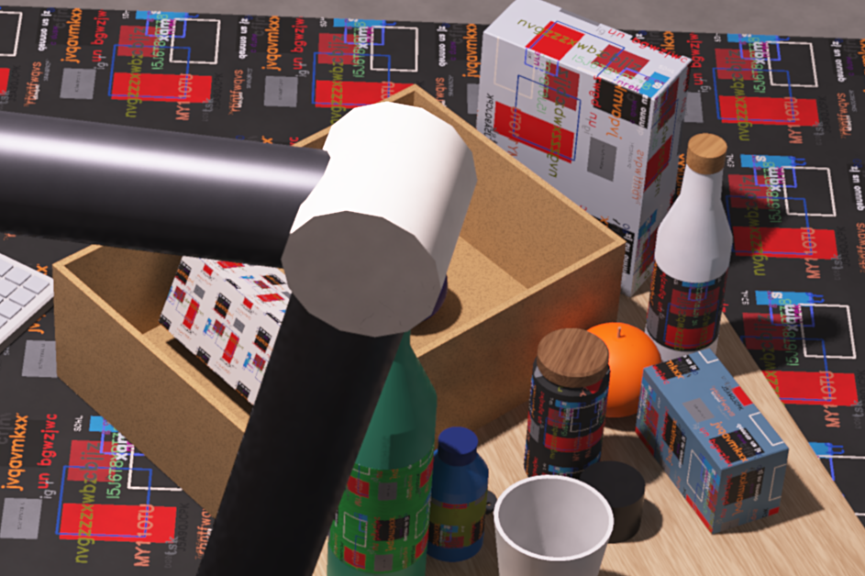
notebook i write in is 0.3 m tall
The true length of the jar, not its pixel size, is 0.12 m.
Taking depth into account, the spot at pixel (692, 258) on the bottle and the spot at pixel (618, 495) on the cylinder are 0.2 m apart.
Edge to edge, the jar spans 0.06 m.
